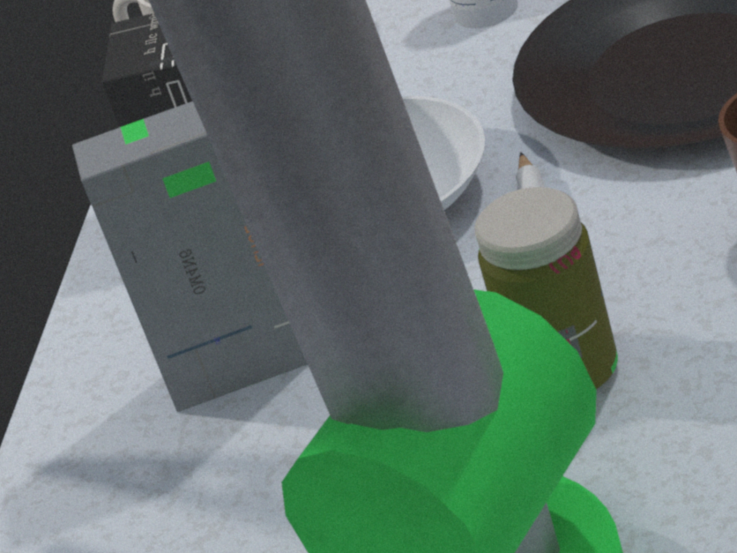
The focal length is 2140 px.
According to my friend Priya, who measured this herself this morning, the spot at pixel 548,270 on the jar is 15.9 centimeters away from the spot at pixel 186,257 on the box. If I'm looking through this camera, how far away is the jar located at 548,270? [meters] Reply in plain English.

The depth is 0.837 meters.

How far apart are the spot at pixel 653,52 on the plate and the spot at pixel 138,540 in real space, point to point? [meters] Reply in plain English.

I get 0.372 meters.

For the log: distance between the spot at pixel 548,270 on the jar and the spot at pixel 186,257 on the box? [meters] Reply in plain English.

You said it's 0.159 meters.

